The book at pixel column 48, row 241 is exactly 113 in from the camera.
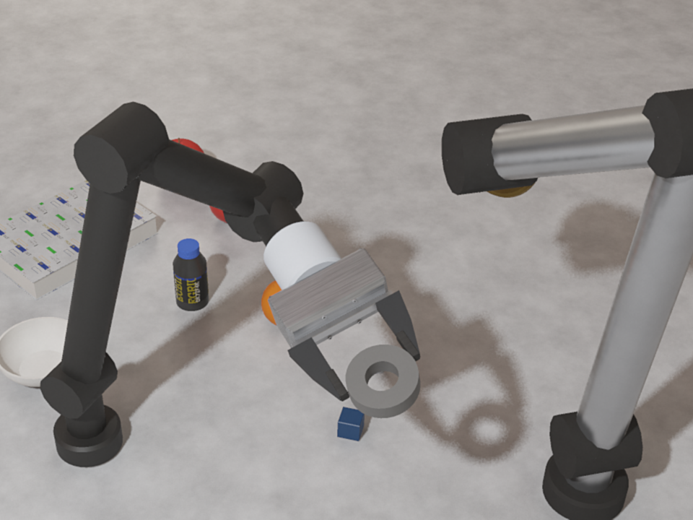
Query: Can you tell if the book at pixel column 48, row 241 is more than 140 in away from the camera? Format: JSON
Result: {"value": false}
